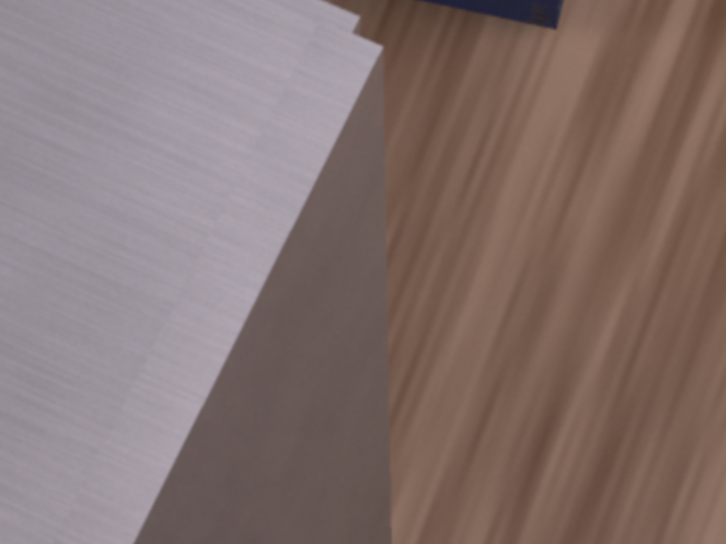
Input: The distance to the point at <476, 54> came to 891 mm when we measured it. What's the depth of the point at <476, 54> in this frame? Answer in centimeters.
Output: 89.1 cm
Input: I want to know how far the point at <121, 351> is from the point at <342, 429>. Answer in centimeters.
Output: 11.5 cm
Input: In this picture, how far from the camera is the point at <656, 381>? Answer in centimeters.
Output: 87.1 cm
